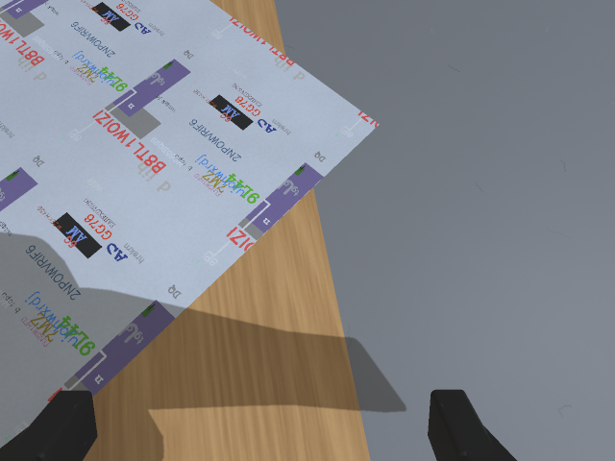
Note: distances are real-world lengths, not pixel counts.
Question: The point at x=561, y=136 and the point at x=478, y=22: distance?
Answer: approximately 54 millimeters

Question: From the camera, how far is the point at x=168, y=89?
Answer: approximately 156 millimeters

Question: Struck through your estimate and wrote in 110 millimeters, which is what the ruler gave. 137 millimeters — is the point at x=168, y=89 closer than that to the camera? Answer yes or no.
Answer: yes

